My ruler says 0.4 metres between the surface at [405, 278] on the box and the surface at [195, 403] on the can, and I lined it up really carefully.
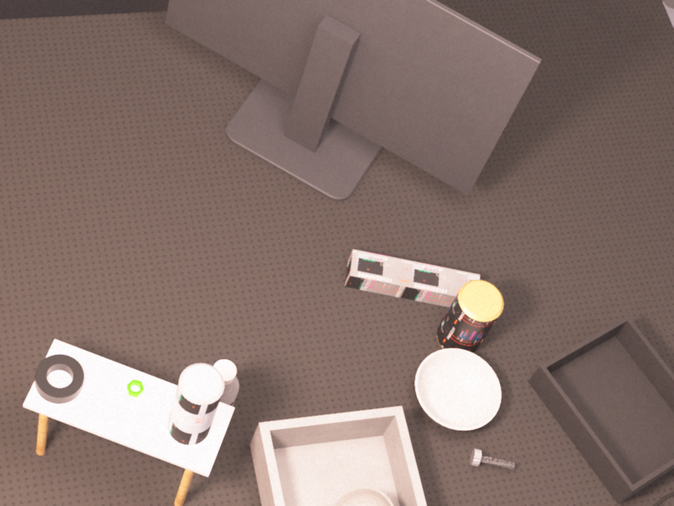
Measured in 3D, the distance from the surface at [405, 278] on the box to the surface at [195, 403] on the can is 0.4 metres.
